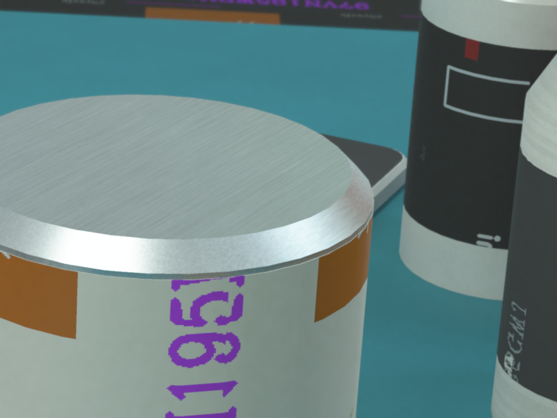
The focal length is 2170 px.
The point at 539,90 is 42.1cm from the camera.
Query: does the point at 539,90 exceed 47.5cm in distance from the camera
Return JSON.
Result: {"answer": false}
